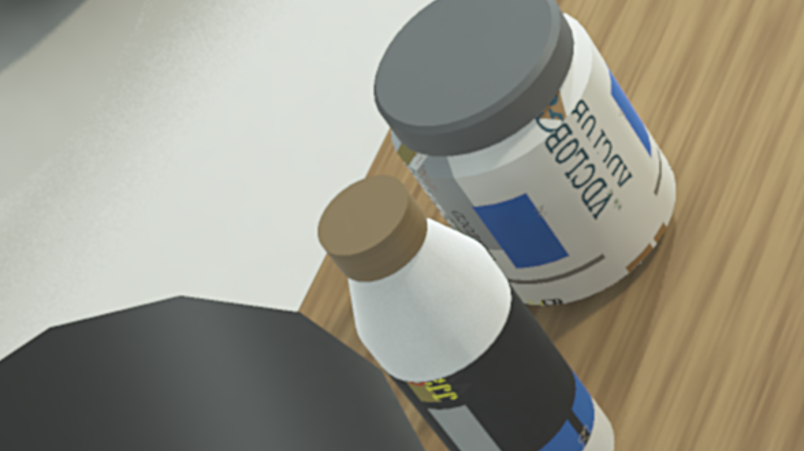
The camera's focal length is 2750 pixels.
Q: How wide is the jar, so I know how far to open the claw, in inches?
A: 2.8 inches
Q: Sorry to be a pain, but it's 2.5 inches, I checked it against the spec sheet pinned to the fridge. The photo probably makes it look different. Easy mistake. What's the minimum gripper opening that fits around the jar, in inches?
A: 2.5 inches
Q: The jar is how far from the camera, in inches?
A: 30.6 inches
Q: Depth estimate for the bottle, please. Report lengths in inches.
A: 28.6 inches
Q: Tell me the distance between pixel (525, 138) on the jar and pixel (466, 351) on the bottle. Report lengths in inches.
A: 3.1 inches
